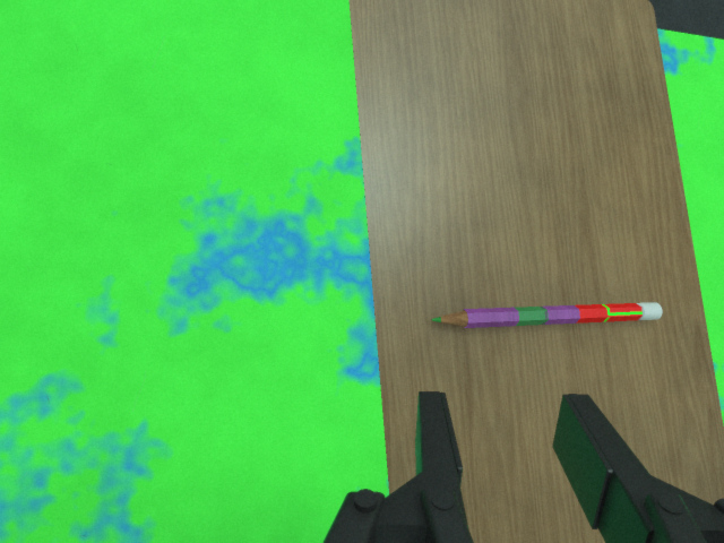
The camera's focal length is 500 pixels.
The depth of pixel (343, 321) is 0.271 meters.
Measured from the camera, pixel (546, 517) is 0.281 meters away.
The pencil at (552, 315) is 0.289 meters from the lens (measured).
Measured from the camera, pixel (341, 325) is 0.27 meters away.
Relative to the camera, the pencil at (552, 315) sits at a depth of 0.289 meters.
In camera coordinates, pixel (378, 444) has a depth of 0.266 meters.
